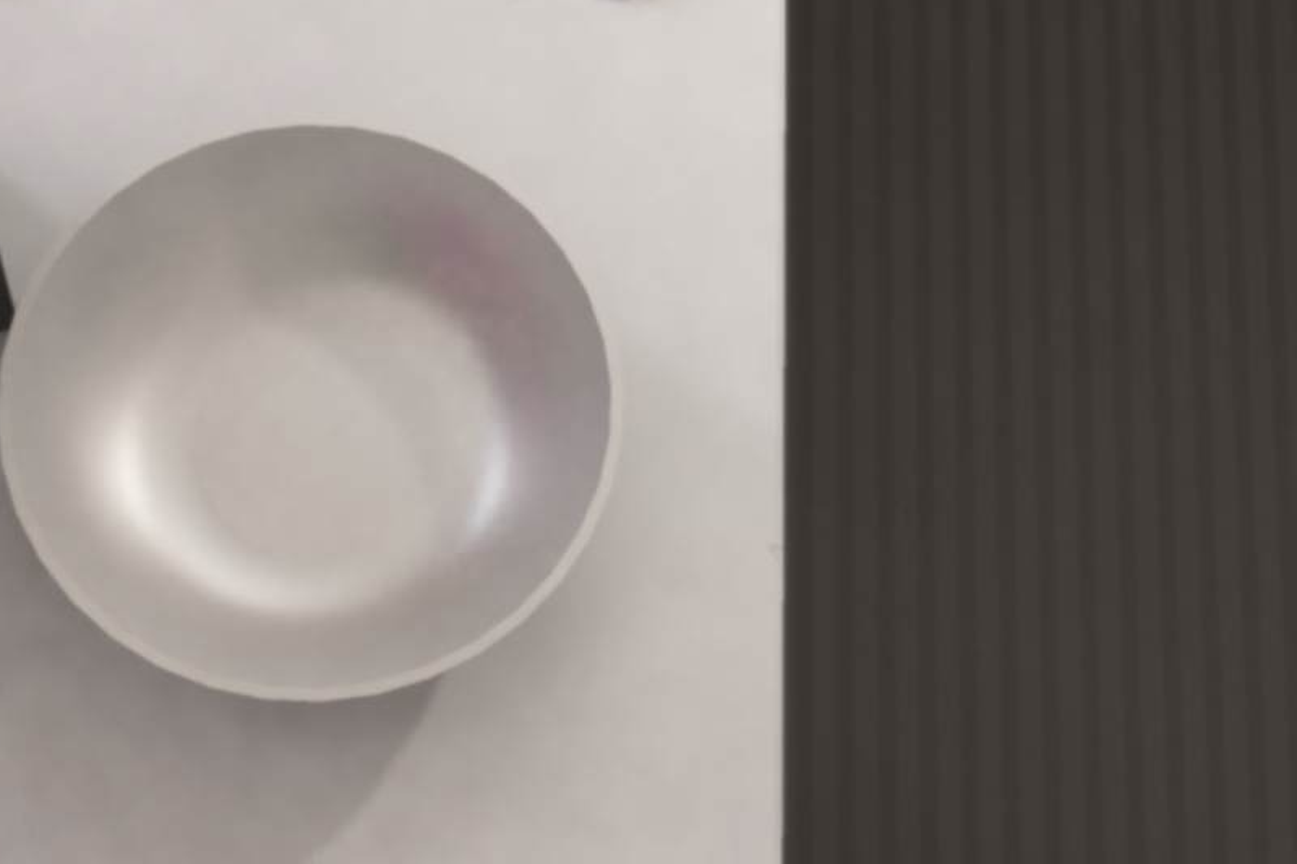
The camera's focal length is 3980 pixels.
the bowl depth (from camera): 101.6 centimeters.
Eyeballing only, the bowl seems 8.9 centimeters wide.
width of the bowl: 15.3 centimeters.
